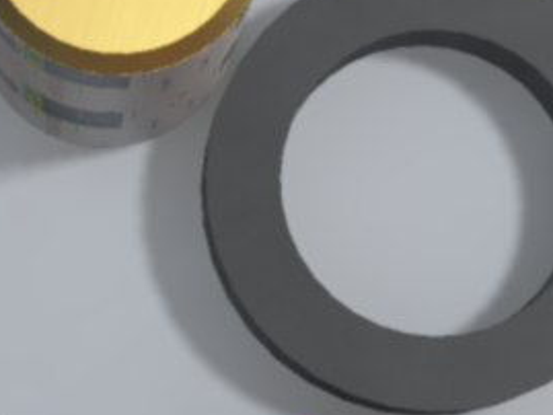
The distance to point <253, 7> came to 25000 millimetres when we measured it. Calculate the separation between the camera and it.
That 25000 millimetres doesn't fit this picture. I'd estimate 781 millimetres.
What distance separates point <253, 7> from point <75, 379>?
about 105 millimetres
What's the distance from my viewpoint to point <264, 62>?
about 755 millimetres
